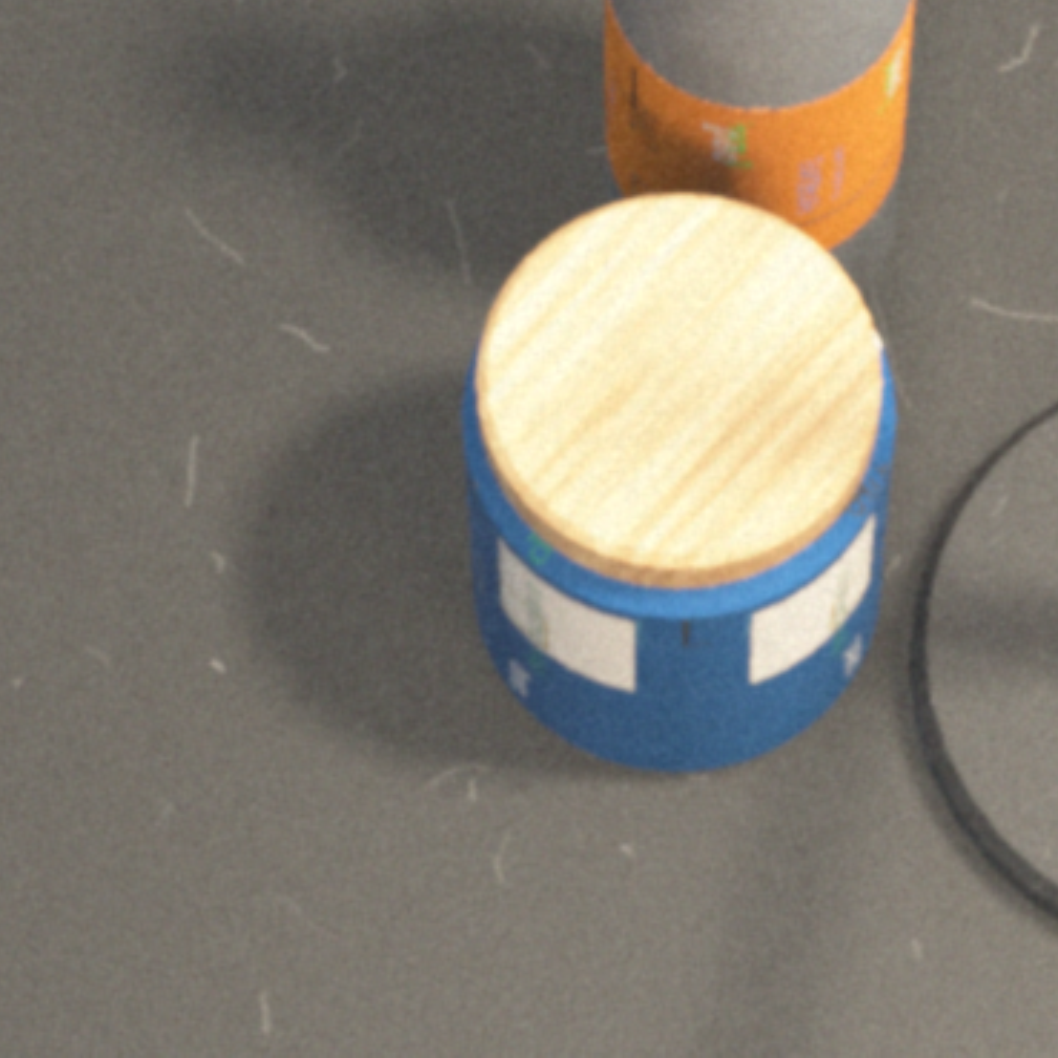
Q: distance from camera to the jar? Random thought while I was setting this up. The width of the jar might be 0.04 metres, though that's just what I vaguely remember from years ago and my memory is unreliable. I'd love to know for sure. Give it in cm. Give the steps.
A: Actual span ≈ 8.0 cm
Edges: (468, 483), (887, 483)
Apparent span = 887 − 468 = 419 px
Focal length ≈ 6960 px
Distance from the camera = focal length × actual span ÷ apparent span = 6960 × 8.0 ÷ 419 = 132.9 cm
